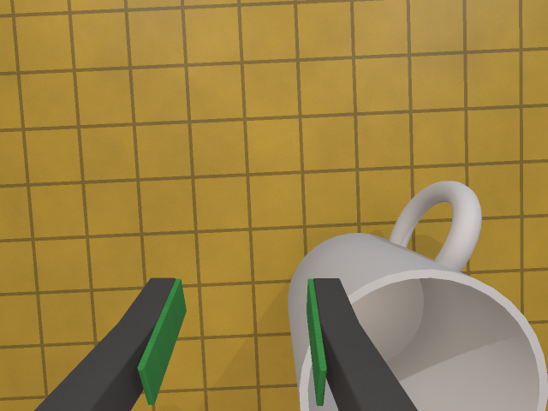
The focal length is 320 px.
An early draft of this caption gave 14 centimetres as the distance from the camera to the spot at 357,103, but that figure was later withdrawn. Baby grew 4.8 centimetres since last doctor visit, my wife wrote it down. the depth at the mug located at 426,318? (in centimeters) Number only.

19.3

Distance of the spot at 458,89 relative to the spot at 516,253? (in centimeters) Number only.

10.9

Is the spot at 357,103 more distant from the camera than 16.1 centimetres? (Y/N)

Y

